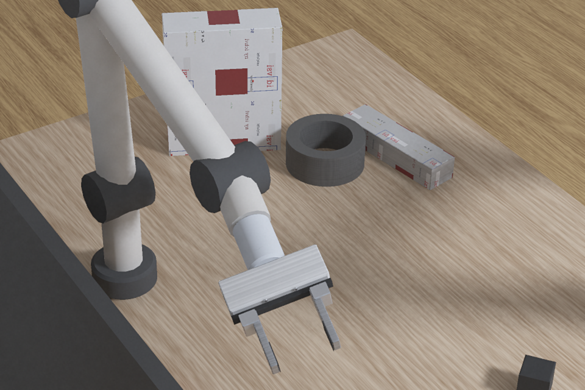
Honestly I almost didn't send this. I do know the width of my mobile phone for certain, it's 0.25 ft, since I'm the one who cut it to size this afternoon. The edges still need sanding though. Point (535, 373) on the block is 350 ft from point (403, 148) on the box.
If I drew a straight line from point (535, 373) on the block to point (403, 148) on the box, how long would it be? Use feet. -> It looks closer to 1.5 ft, so I'd double-check that 350 ft.
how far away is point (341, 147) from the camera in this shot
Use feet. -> I'd say 6.7 ft.
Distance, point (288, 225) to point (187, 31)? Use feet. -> That's roughly 1 ft.
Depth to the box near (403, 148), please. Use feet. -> 6.5 ft.
